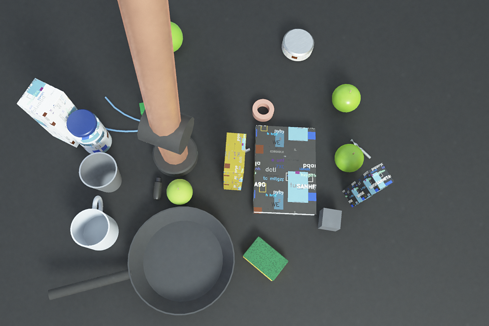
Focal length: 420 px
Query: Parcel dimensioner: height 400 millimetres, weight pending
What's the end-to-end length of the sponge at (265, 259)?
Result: 90 millimetres
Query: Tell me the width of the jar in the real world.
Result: 67 millimetres
